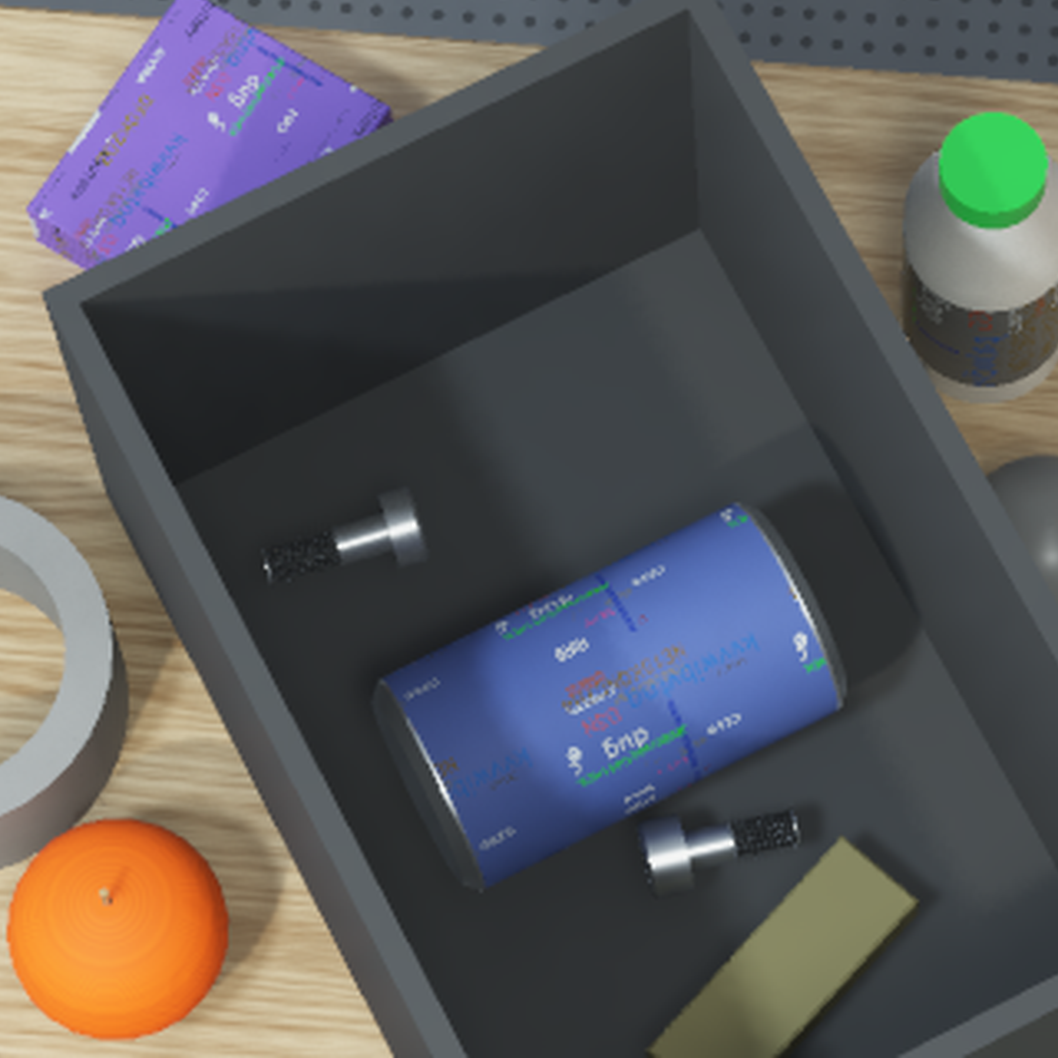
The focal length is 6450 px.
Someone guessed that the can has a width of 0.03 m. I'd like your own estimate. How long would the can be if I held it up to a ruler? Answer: 0.12 m
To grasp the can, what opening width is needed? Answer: 0.06 m
